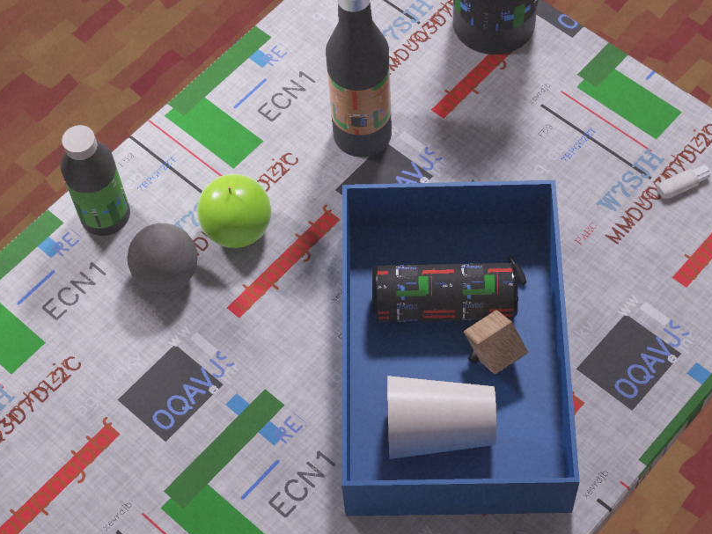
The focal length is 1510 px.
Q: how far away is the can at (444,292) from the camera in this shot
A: About 4.6 feet.
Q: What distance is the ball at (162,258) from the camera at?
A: About 4.6 feet.
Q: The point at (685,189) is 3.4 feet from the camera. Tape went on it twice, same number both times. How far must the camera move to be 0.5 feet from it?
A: 2.9 feet.
